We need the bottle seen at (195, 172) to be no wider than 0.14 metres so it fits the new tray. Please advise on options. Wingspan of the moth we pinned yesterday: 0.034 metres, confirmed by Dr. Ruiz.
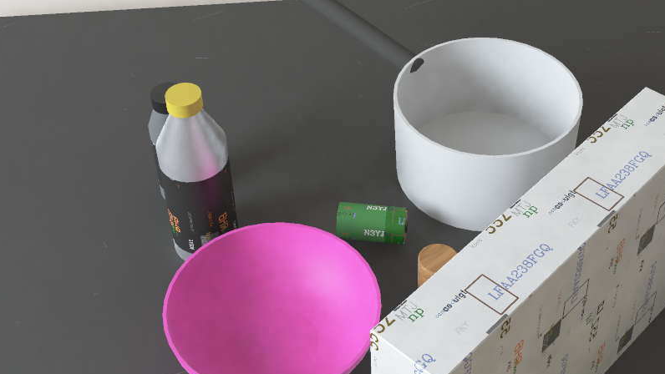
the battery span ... 0.062 metres.
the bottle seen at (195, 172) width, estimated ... 0.058 metres.
